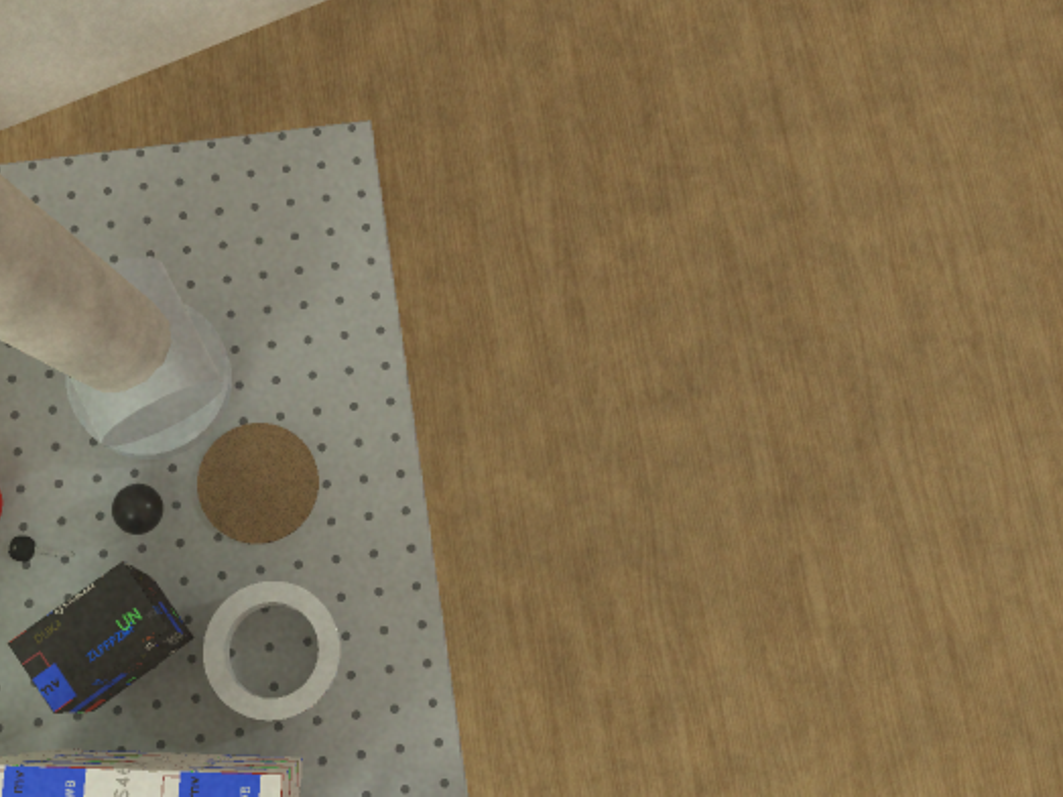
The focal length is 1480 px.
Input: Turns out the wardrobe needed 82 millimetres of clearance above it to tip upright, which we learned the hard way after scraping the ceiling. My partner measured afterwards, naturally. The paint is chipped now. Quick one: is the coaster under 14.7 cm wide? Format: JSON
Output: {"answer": true}
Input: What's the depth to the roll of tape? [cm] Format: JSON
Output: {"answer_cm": 119.3}
